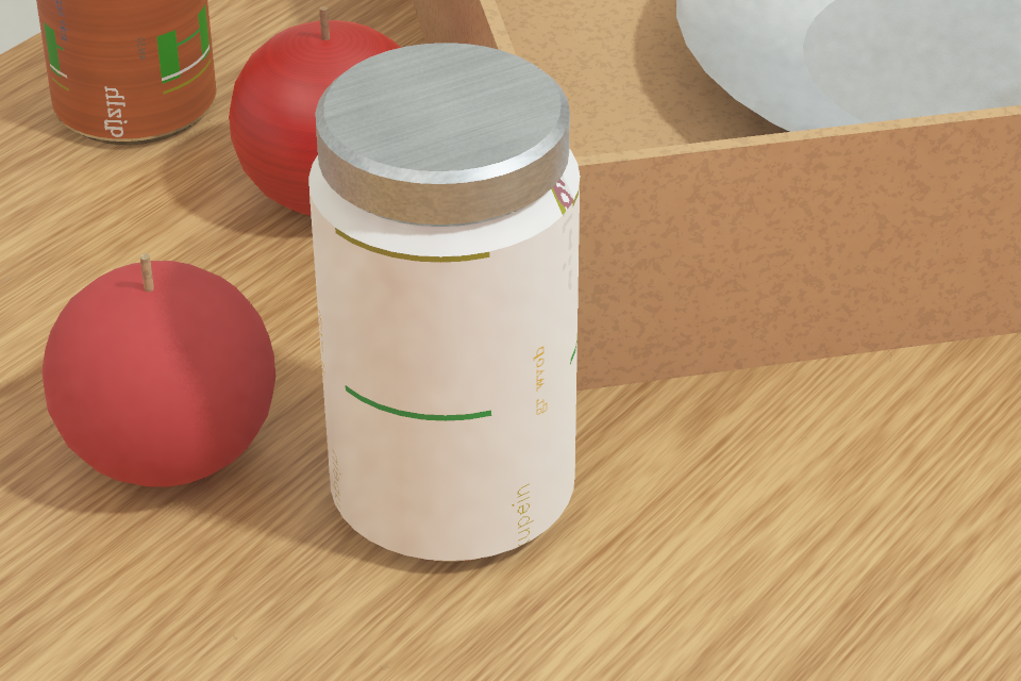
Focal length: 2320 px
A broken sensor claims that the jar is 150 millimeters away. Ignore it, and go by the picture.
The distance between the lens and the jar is 528 millimeters.
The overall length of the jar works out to 128 millimeters.
